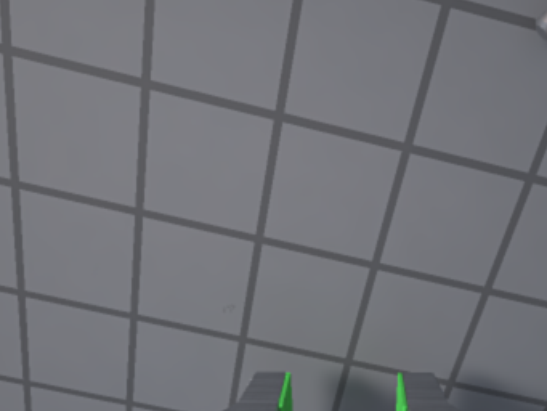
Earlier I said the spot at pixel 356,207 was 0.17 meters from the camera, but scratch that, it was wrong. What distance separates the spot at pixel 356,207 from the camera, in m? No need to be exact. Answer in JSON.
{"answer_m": 0.13}
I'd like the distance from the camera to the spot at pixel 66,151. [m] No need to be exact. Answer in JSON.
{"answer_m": 0.14}
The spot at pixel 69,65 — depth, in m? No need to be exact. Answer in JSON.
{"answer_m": 0.13}
